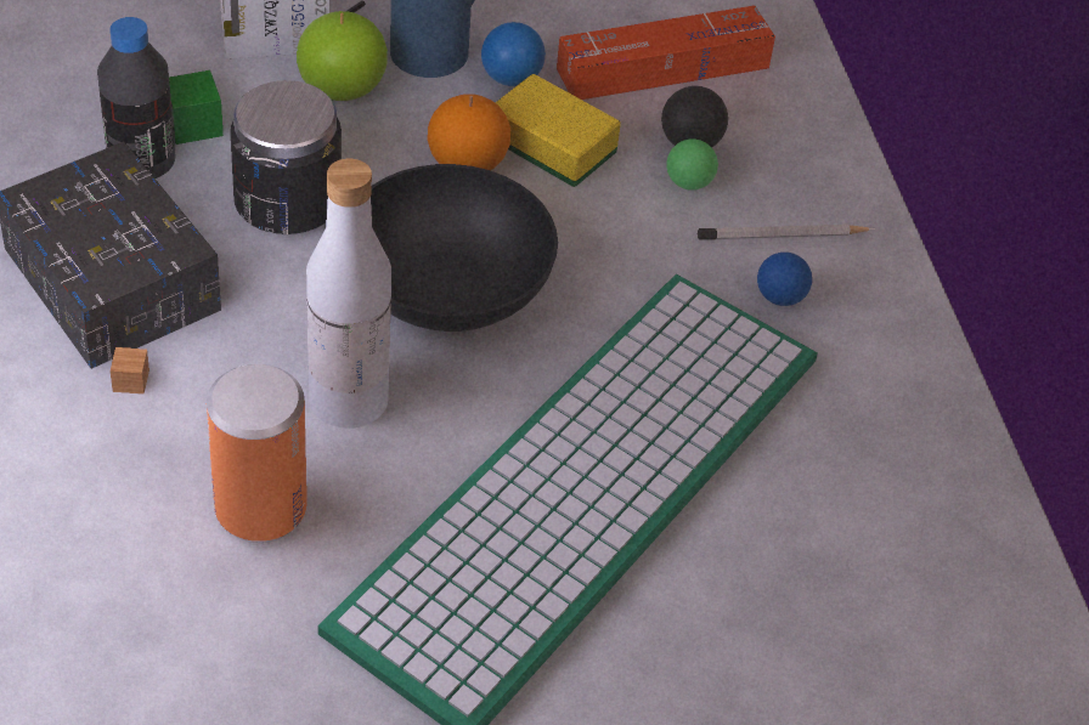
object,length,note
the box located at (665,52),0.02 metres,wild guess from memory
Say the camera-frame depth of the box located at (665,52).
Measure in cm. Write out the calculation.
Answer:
Real size ≈ 19.7 cm
Edge pixels: (557, 70), (774, 35)
Size in pixels = √((774 - 557)² + (70 - 35)²) = 220 px
Focal length ≈ 1920 px
Distance = focal length × real size / size in pixels = 1920 × 19.7 / 220 = 171.9 cm
